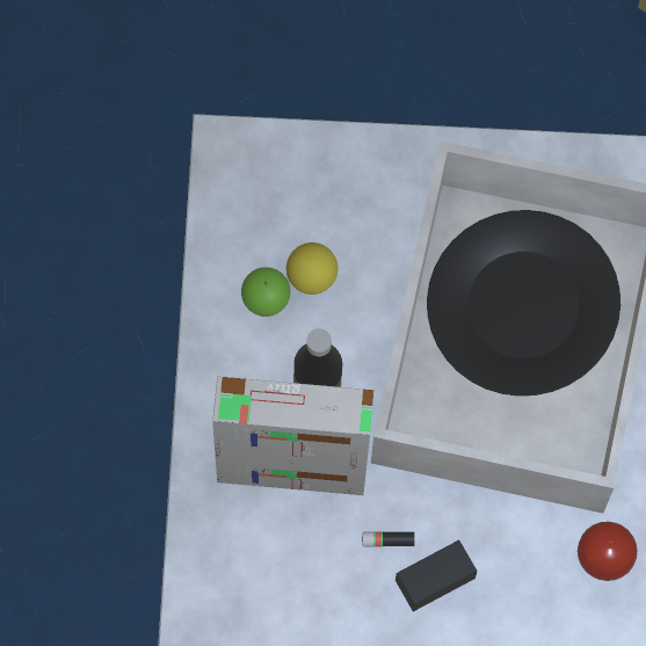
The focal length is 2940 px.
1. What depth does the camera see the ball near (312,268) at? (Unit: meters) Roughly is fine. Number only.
3.7
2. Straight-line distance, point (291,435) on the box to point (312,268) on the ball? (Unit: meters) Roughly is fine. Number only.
0.3
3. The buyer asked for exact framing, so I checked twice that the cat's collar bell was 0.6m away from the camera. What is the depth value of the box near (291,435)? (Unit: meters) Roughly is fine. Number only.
3.5
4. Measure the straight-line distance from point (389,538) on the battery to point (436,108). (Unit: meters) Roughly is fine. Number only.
1.2
